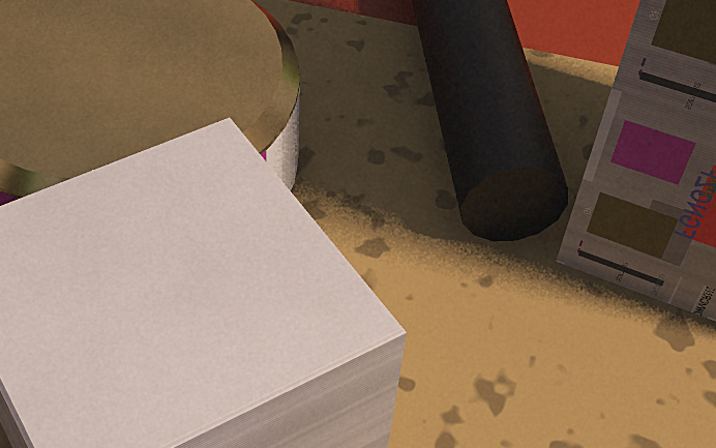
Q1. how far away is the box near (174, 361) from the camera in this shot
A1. 16.1 cm.

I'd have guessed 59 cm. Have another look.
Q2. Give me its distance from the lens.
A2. 16.1 cm.

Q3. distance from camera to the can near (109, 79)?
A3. 23.1 cm.

